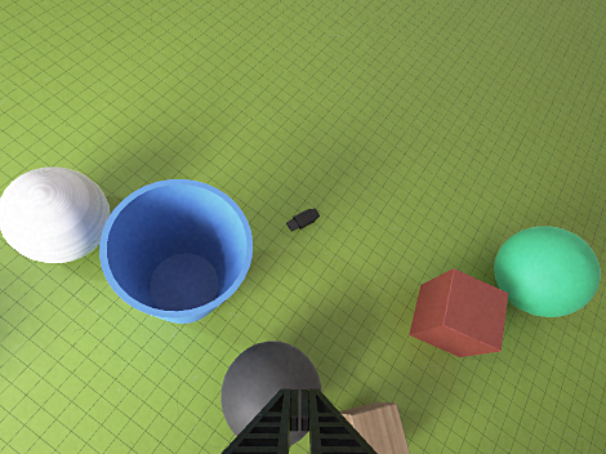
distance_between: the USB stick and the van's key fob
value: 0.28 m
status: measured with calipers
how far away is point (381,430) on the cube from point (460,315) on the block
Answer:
0.085 m or so.
